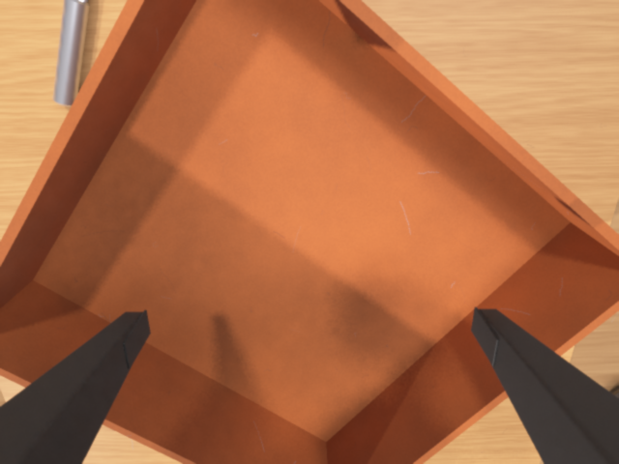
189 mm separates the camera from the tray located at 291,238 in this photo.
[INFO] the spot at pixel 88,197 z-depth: 181 mm
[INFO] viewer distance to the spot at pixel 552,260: 182 mm
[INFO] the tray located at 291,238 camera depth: 189 mm
